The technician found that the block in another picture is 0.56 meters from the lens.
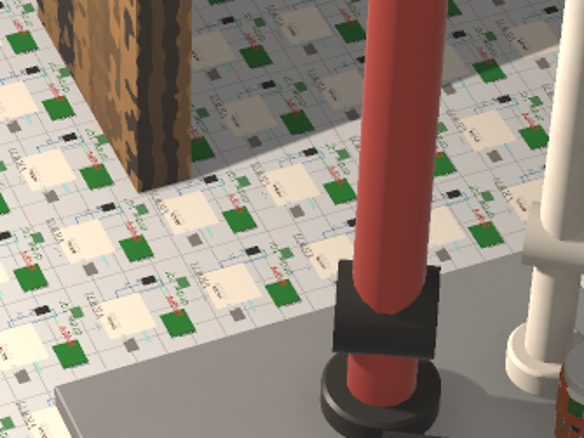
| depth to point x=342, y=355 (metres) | 3.19 |
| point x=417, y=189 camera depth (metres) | 2.94 |
